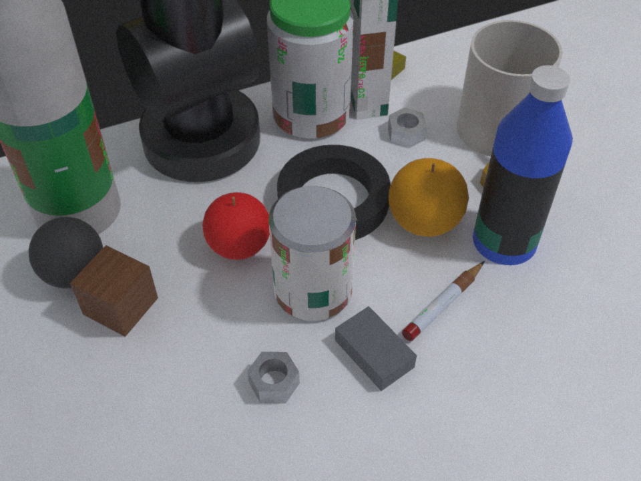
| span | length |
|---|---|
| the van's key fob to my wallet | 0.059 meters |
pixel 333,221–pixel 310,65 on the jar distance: 0.21 meters
